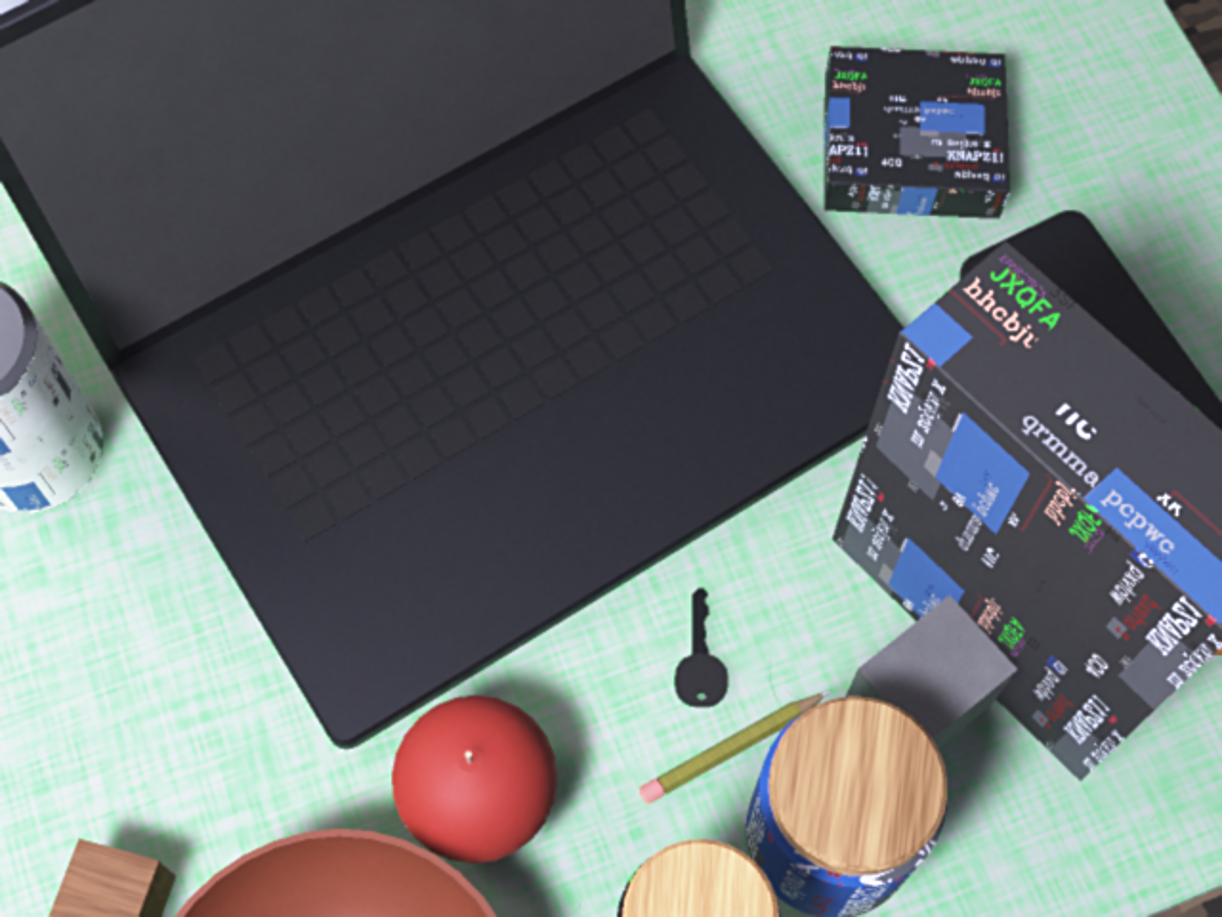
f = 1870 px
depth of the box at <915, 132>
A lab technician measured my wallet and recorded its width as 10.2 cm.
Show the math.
Physical size: about 9.0 cm
Endpoints: (825, 128), (1006, 136)
Apparent size = sqrt((1006 - 825)^2 + (136 - 128)^2) = 181 px
Depth = focal length * physical size / apparent size = 1870 * 9.0 / 181 = 93.0 cm
